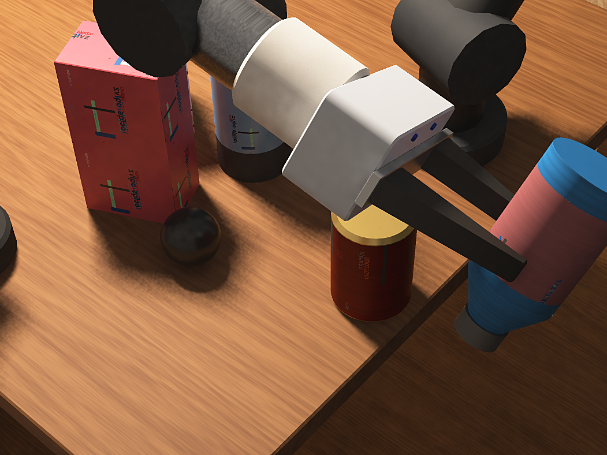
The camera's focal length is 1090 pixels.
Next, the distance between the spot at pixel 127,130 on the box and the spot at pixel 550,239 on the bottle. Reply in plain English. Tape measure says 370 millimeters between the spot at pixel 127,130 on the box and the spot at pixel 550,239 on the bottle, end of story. I get 370 millimeters.
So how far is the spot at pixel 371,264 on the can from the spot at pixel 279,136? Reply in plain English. 217 millimeters
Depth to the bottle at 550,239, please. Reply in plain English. The camera is 430 millimeters from the bottle at 550,239.
